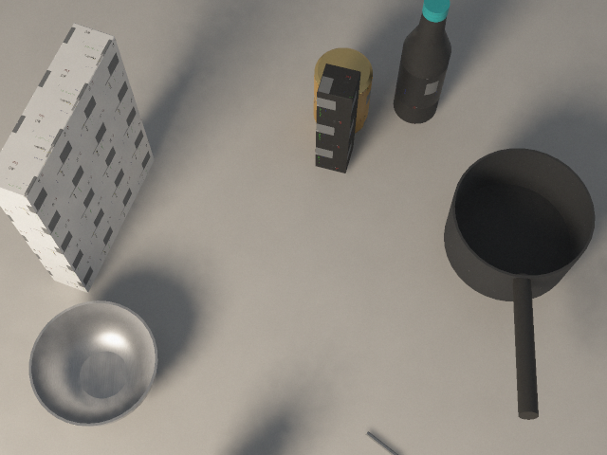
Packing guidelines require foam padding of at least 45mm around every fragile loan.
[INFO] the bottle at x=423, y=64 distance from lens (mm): 1154
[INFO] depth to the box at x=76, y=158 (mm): 1010
